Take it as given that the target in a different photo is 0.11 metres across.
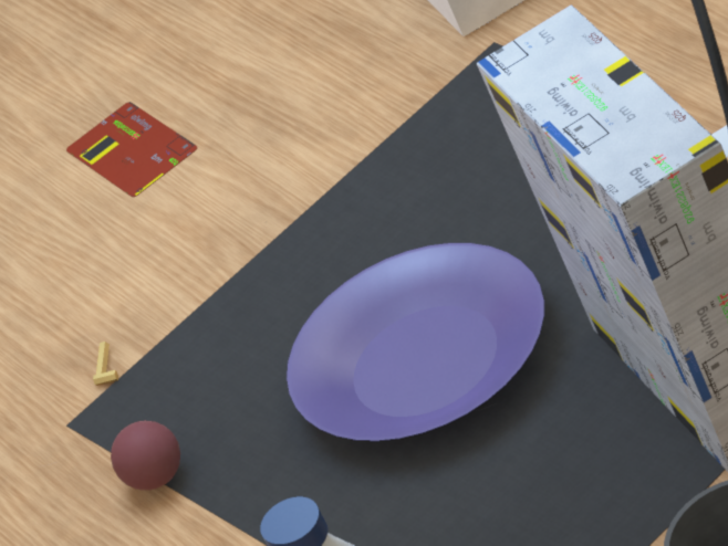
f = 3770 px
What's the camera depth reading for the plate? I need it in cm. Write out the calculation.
True size ≈ 15.5 cm
Endpoints: (294, 402), (537, 281)
Apparent size = √((537 - 294)² + (402 - 281)²) = 271 px
Distance from the camera = focal length × true size / apparent size = 3770 × 15.5 / 271 = 215.6 cm
